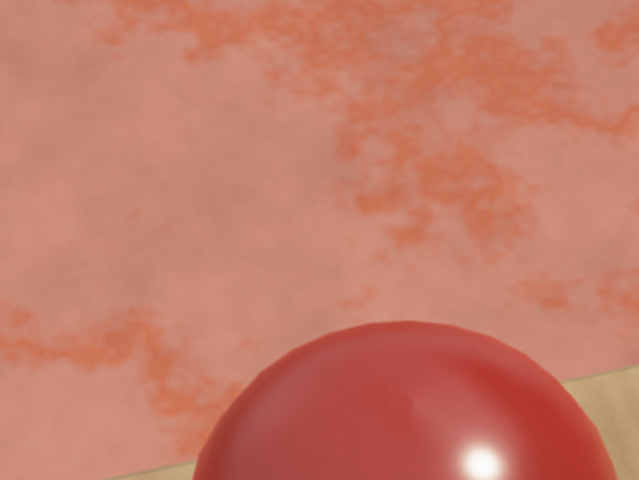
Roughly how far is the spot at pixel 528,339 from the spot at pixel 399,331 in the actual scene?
106 cm
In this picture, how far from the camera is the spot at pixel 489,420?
25.2 cm
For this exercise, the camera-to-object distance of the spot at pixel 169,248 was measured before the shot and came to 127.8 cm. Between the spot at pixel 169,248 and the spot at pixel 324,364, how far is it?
103.9 cm
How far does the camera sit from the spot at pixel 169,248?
127.8 cm
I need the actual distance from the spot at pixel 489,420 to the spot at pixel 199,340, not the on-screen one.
100.8 cm
